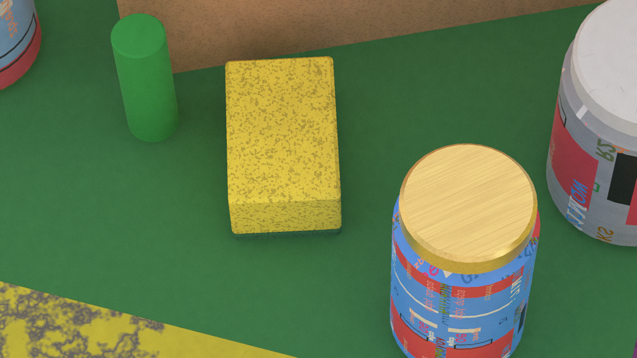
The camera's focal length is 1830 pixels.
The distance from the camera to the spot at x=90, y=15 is 40.2 inches.
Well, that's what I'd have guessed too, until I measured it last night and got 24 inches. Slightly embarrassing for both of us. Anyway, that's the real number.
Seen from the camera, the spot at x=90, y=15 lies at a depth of 24 inches.
